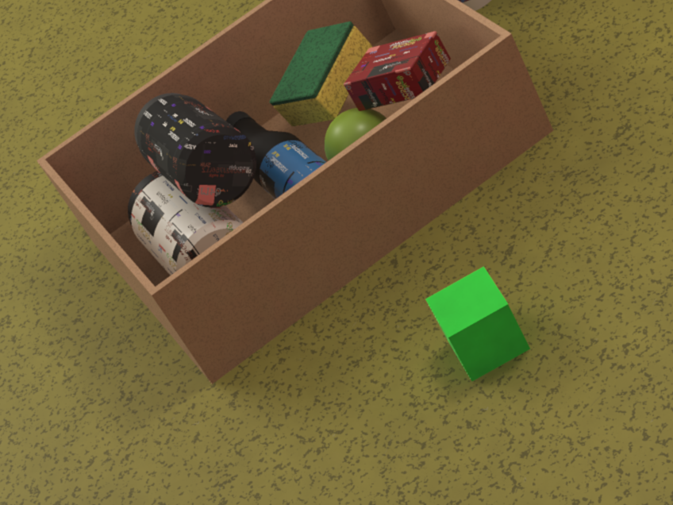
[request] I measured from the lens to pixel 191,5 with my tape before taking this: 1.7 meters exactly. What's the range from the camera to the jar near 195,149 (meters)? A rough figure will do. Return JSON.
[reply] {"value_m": 1.3}
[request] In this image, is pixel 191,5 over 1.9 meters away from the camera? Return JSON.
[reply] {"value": false}
